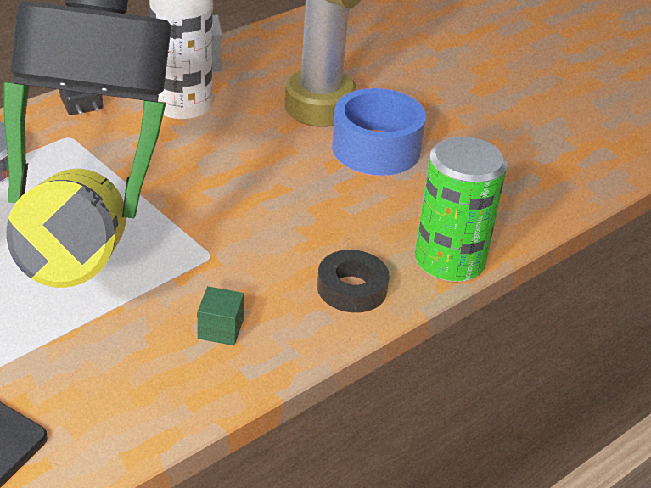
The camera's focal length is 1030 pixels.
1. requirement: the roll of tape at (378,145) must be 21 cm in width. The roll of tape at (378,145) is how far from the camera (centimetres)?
105.4 cm.
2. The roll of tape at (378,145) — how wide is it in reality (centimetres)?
About 9.2 cm.
